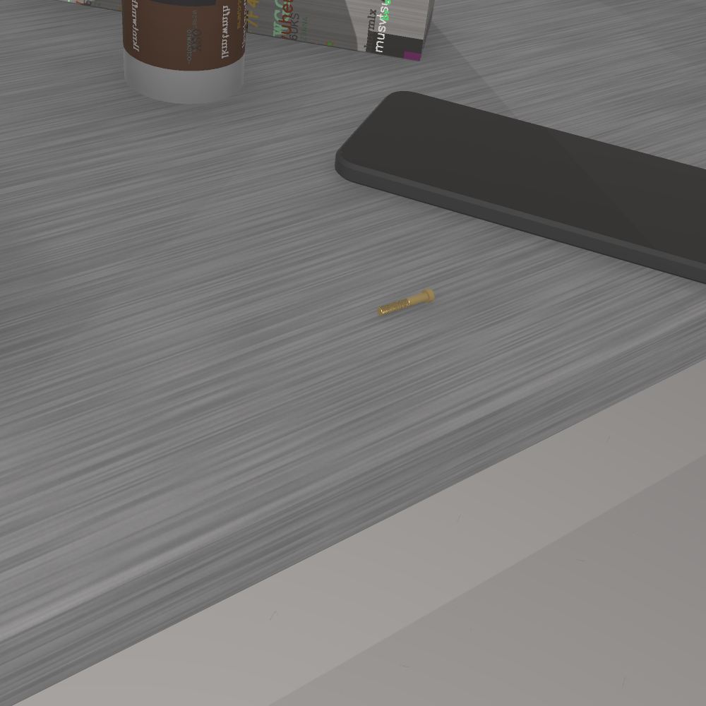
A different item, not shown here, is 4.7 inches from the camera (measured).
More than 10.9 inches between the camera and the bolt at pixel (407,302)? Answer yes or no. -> Yes.
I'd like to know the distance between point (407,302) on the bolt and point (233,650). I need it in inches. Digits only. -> 40.4
